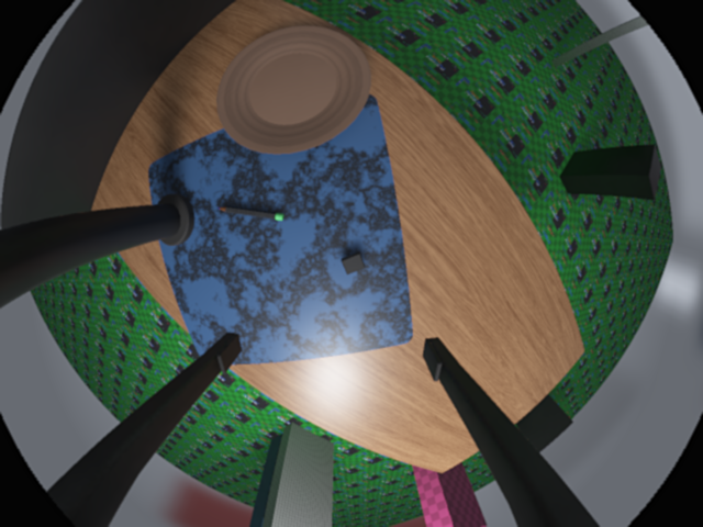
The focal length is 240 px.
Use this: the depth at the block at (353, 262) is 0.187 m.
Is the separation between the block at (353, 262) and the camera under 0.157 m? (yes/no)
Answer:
no
